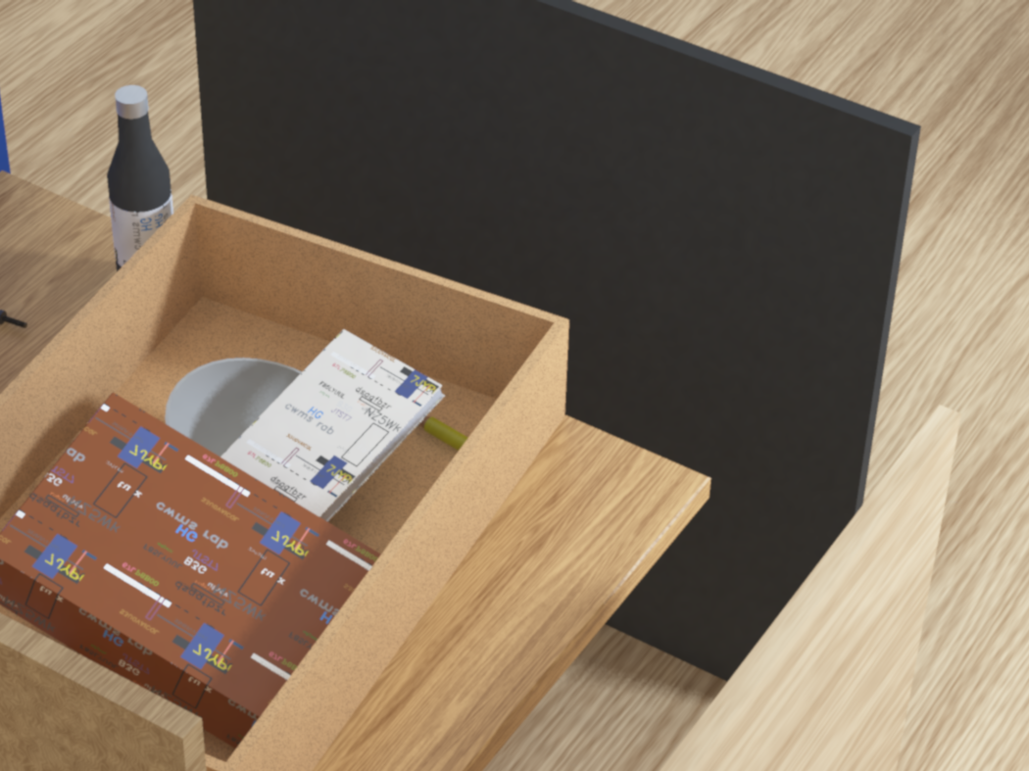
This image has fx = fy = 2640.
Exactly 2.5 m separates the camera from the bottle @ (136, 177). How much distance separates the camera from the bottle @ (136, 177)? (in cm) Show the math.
Distance from the camera = 250.0 cm (given)
Answer: 250.0 cm
